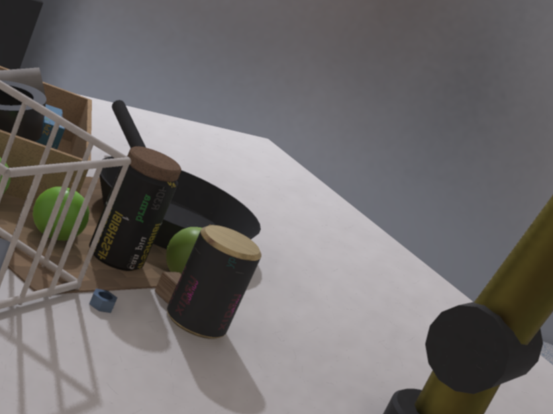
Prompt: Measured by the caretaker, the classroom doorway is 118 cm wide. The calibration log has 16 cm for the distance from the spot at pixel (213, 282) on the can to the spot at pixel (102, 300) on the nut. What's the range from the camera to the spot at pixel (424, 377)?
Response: About 178.5 cm.

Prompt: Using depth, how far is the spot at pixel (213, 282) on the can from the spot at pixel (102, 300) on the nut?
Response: 16 cm.

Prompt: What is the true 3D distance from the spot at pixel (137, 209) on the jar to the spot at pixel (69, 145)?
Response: About 54.4 cm.

